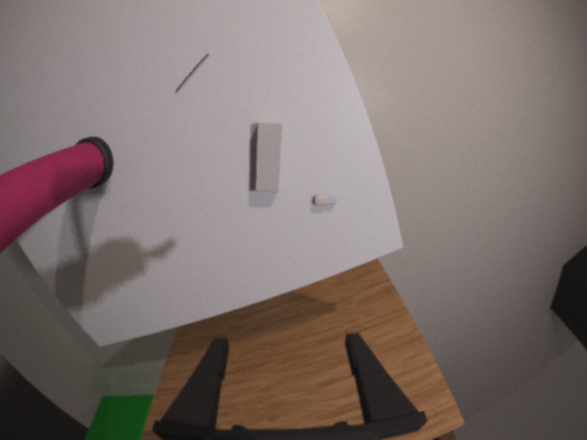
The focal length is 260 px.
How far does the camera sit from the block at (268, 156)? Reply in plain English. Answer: About 36.7 cm from the camera.
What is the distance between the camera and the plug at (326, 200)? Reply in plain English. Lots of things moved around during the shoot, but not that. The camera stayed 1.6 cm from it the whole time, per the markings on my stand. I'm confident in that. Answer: That 1.6 cm doesn't fit this picture. I'd estimate 40.7 cm.
